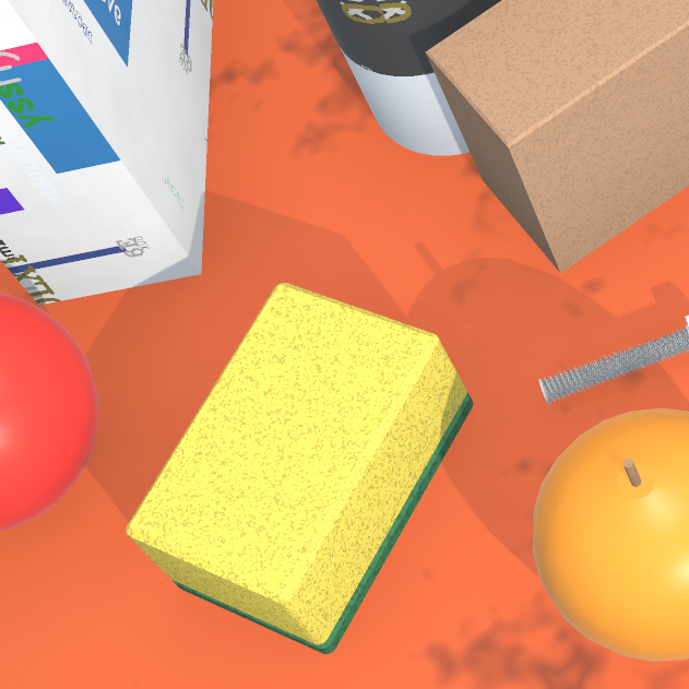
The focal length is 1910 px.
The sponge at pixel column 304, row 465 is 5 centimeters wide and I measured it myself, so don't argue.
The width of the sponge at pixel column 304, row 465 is 5 centimeters.
